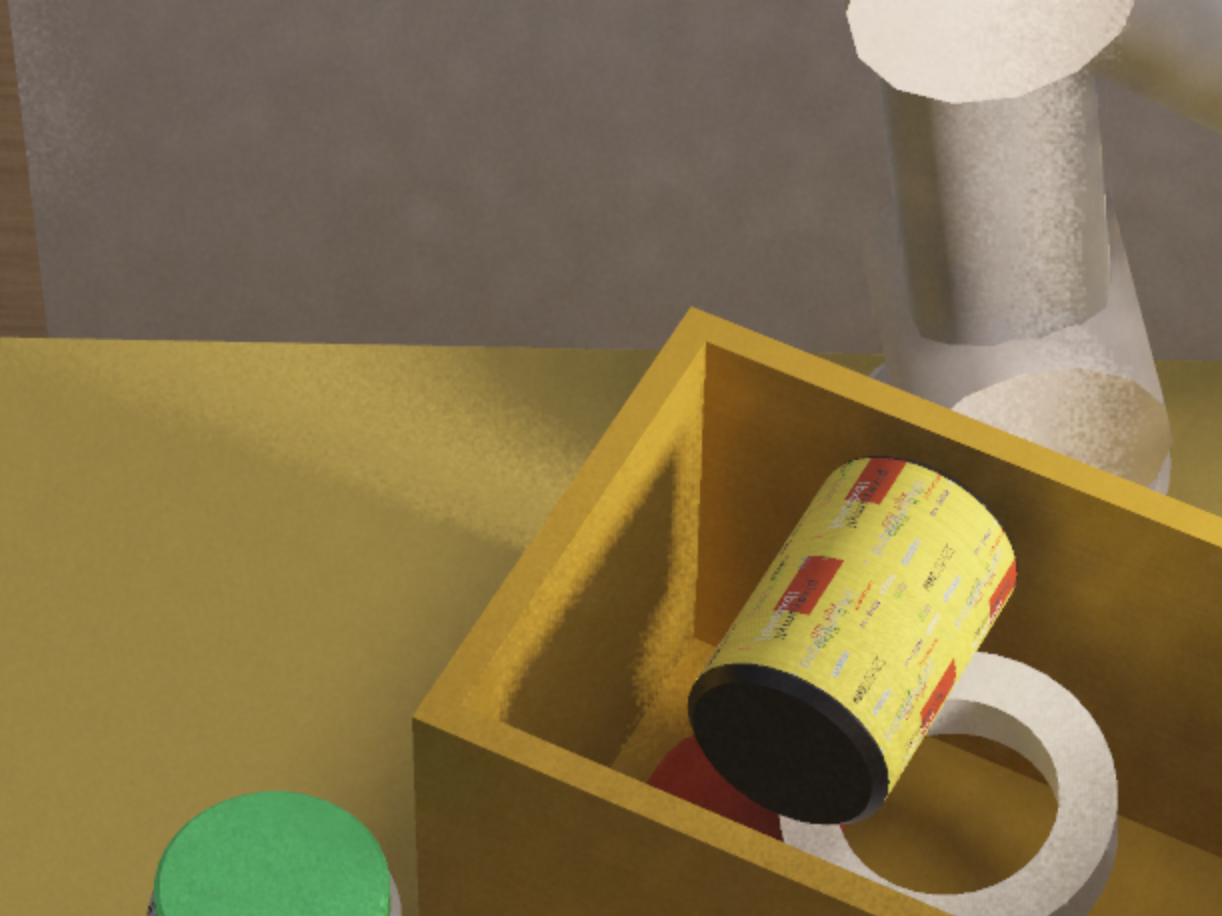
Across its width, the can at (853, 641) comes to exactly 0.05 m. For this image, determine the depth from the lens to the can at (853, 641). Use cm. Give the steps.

Actual span = 5.0 cm (from the question)
Edges: (762, 581), (945, 698)
Apparent span = sqrt((945 - 762)^2 + (698 - 581)^2) = 217 px
Focal length ≈ 5090 px
Distance = focal length * actual span / apparent span = 5090 * 5.0 / 217 = 117.3 cm
